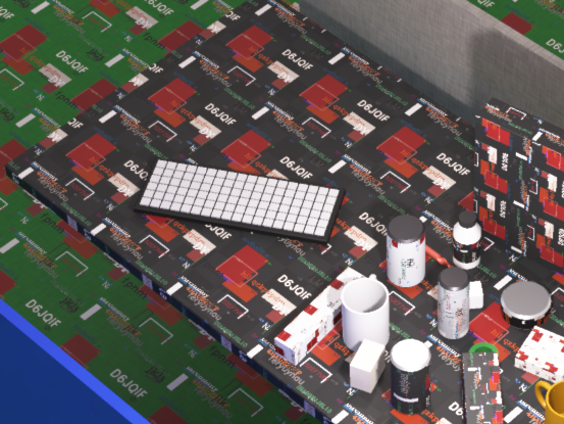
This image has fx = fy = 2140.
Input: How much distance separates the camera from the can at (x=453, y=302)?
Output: Roughly 3.54 m.
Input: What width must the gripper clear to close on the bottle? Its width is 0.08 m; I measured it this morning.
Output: 0.08 m.
